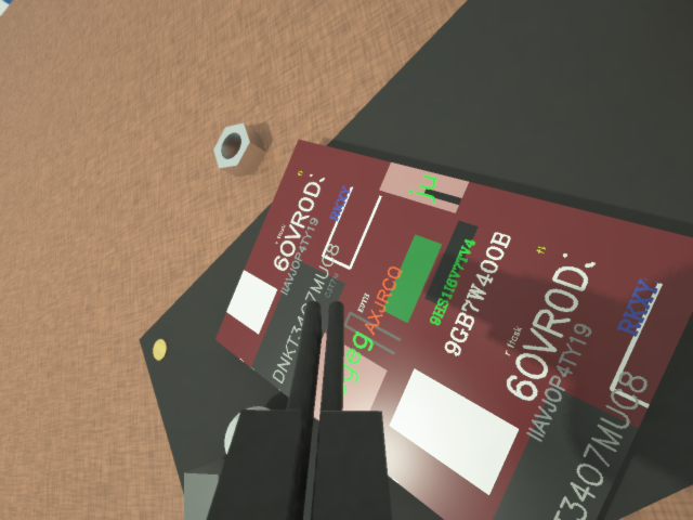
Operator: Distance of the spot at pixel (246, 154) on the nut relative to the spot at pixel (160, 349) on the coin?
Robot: Approx. 19.8 centimeters
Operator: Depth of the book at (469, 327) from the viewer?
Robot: Approx. 19.2 centimeters
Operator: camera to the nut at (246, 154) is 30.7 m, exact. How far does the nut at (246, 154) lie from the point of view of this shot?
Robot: I think there's been a mix-up: it looks like 30.7 centimeters, not 30.7 m.
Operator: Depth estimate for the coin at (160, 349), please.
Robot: Approx. 34 centimeters
